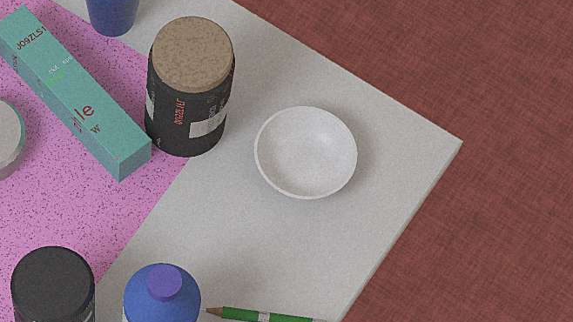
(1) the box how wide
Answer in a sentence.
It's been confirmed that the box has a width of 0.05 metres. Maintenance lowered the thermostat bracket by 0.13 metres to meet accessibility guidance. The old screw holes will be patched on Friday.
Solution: The physical width of the box comes out to 0.05 metres.
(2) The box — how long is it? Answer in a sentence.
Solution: The longest visible dimension of the box is 0.19 metres.
